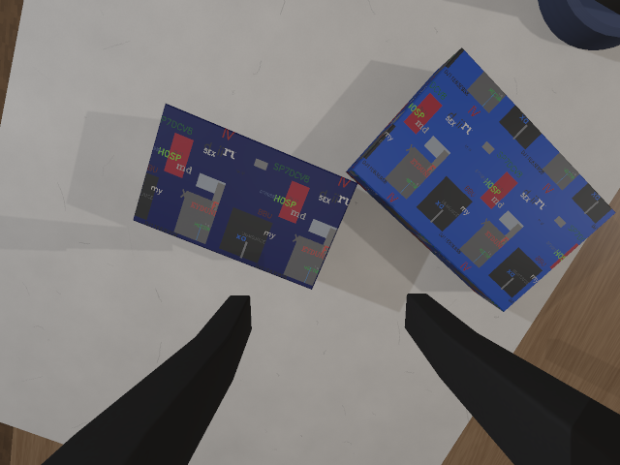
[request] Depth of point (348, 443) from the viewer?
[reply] 244 millimeters
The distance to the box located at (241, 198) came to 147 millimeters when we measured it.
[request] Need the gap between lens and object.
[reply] 147 millimeters
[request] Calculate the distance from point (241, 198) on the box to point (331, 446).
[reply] 242 millimeters
